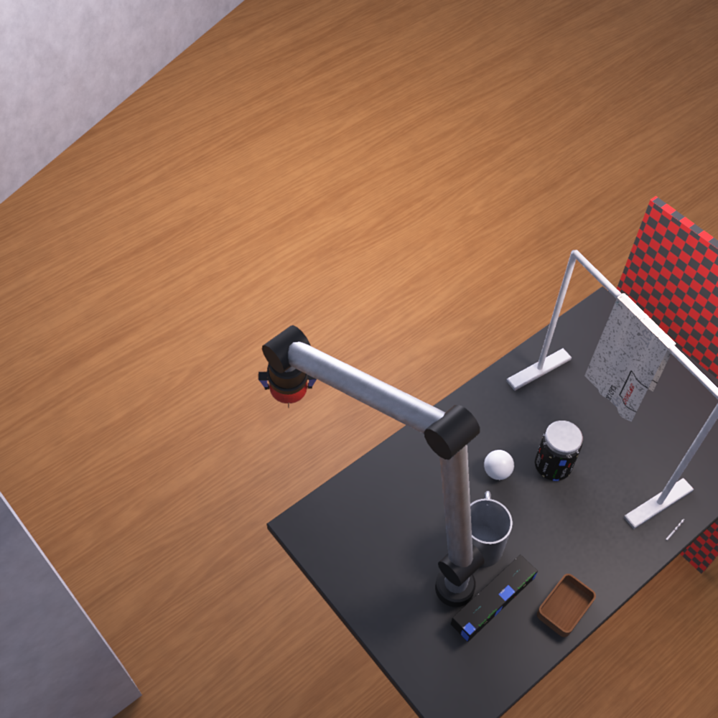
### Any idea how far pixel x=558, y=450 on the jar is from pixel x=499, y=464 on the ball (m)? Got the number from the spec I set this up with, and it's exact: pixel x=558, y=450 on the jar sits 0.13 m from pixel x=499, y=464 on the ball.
0.13

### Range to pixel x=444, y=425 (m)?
1.35

